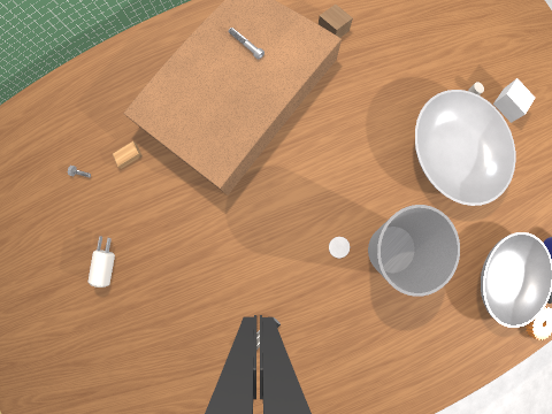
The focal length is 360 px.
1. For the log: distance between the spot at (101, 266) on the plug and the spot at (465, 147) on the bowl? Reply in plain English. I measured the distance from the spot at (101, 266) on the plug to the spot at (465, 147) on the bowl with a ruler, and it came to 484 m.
Roughly 484 mm. The 484 m figure must have the wrong number or unit.
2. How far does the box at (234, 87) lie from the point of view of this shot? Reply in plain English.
The camera is 386 mm from the box at (234, 87).
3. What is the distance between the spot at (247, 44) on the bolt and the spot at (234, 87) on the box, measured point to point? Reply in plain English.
Close to 56 mm.
